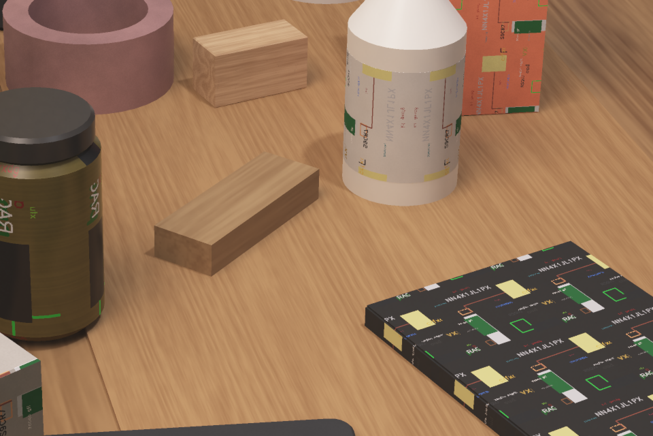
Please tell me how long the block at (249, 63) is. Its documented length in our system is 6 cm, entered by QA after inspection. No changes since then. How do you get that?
Real span = 6.0 cm (your figure)
Answer: 6.0 cm
